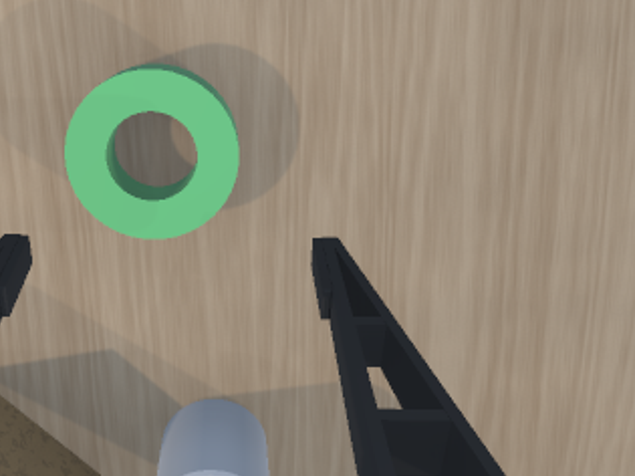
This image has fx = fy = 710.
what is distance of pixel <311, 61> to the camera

Maybe 25.6 cm.

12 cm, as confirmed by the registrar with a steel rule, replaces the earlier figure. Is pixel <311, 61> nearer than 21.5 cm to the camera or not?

Yes

